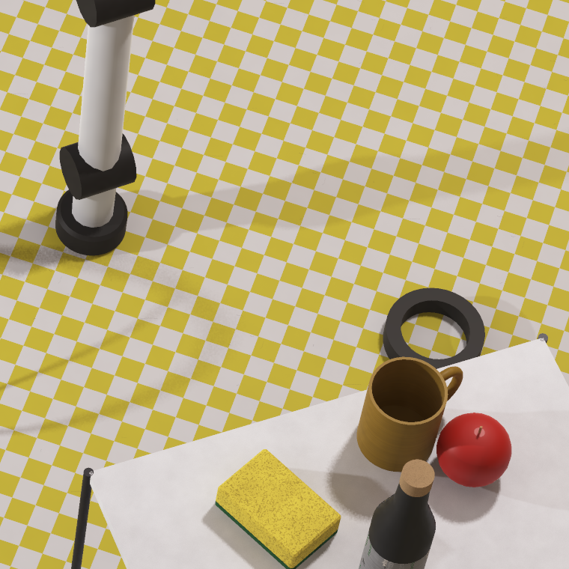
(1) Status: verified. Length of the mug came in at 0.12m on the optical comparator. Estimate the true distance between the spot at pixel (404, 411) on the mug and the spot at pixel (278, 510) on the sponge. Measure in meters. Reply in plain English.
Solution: Straight-line distance, the spot at pixel (404, 411) on the mug to the spot at pixel (278, 510) on the sponge: 0.2m.
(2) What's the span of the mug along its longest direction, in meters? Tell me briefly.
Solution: The longest visible dimension of the mug is 0.12m.
